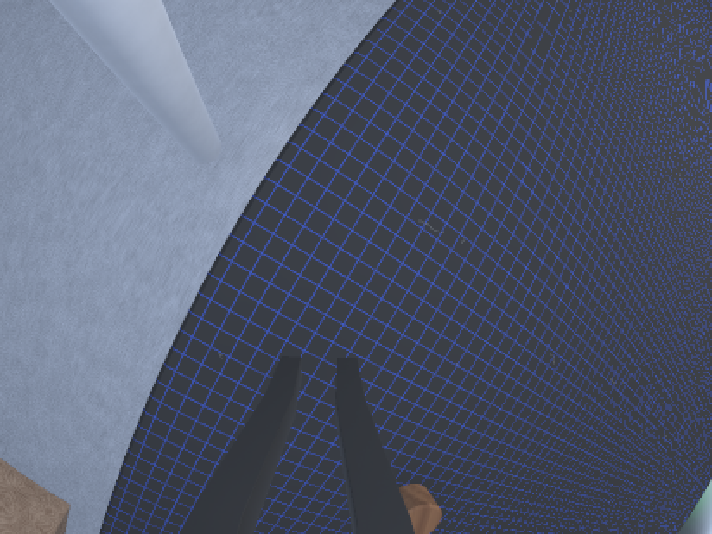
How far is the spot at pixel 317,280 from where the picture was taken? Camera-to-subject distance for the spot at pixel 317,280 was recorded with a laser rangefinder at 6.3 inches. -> 6.3 inches.
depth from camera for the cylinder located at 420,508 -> Around 6.4 inches.
